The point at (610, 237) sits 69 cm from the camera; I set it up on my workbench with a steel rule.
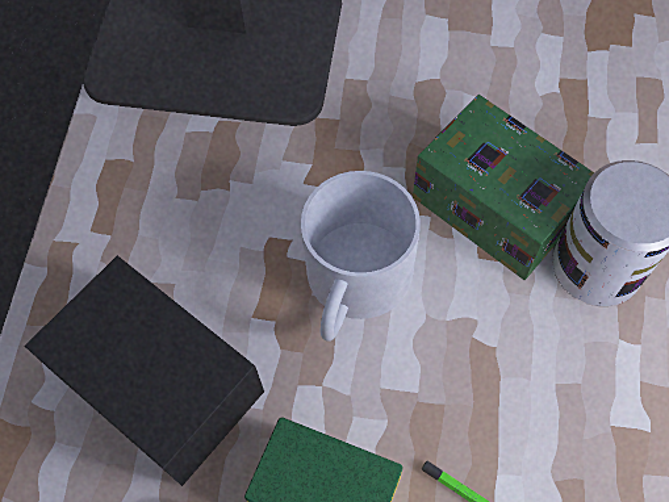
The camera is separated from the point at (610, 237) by 69 cm.
